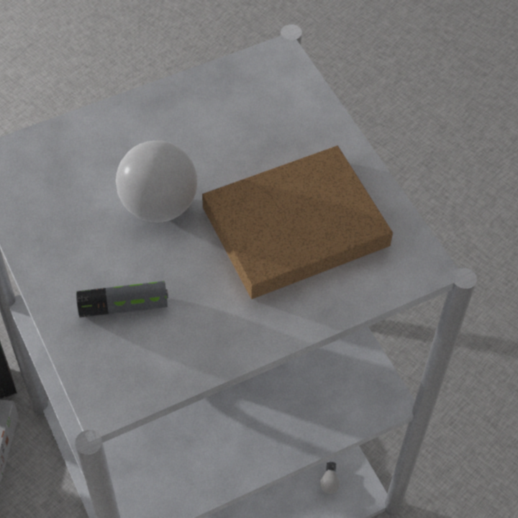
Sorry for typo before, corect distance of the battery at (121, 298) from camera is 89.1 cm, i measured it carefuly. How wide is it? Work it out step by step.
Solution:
Distance ~ 89.1 cm (given)
Edge pixels: (120, 285), (123, 311)
Size in the image = sqrt((123 - 120)**2 + (311 - 285)**2) = 26 px
Focal length ~ 1140 px
Physical size = distance * size in the image / focal length = 89.1 * 26 / 1140 = 2.0 cm
